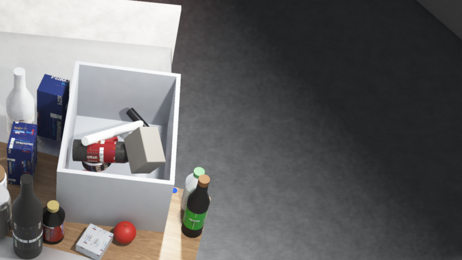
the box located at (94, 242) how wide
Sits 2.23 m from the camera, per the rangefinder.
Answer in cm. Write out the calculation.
Distance = 223.0 cm (from the question)
Endpoints: (81, 235), (107, 248)
Span in the image = √((107 - 81)² + (248 - 235)²) = 29 px
Focal length ≈ 840 px
Real span = distance × span in the image / focal length = 223.0 × 29 / 840 = 7.7 cm
